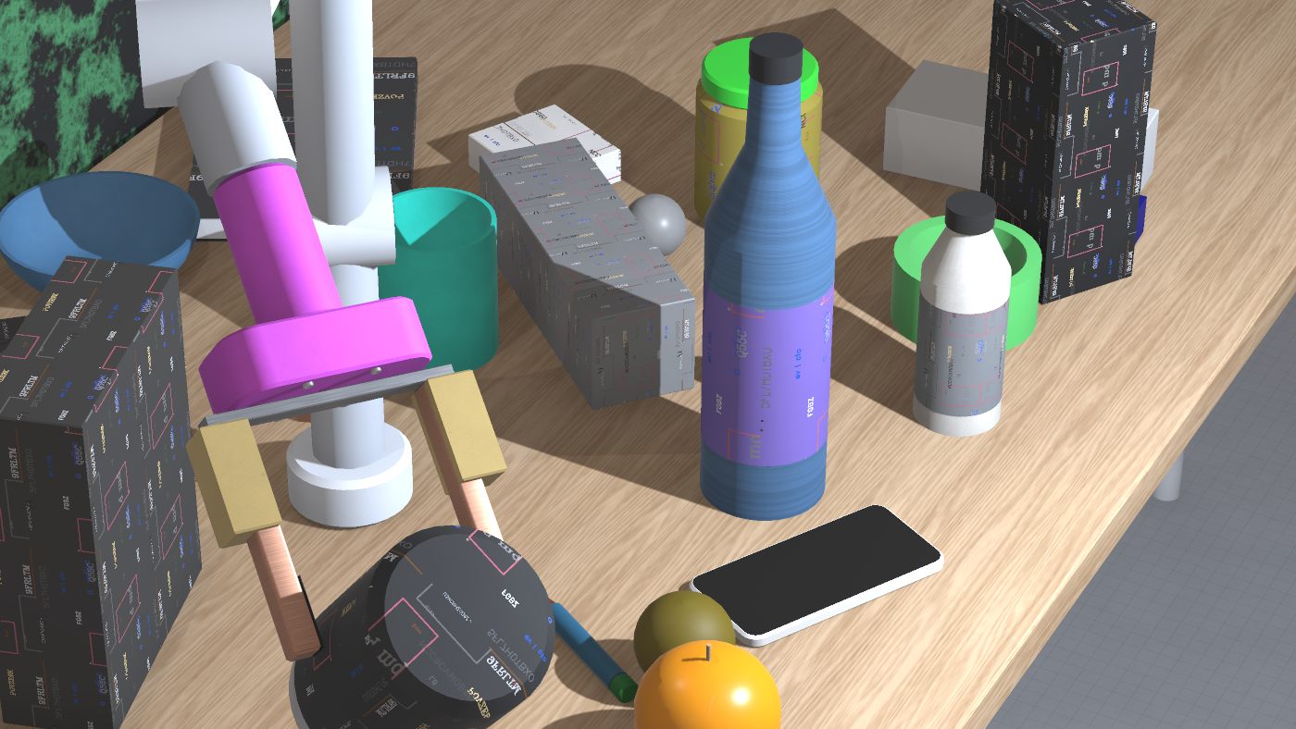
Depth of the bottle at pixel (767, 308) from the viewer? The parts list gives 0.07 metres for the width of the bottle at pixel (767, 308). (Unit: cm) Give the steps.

Physical size = 7.0 cm (your figure)
Opposite edges: (703, 275), (833, 278)
Size in the image = √((833 − 703)² + (278 − 275)²) = 130 px
Focal length ≈ 3440 px
Depth = focal length × physical size ÷ size in the image = 3440 × 7.0 ÷ 130 = 185.2 cm
